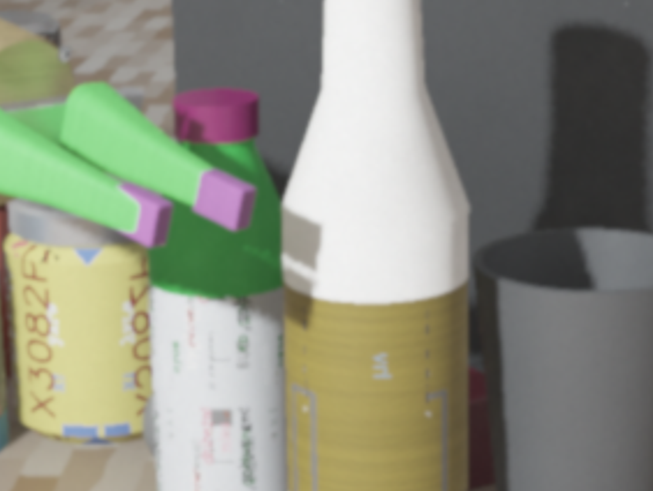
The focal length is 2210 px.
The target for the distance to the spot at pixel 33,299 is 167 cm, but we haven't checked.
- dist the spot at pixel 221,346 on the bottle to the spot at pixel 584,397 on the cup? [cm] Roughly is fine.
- 13 cm
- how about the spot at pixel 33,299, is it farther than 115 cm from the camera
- no
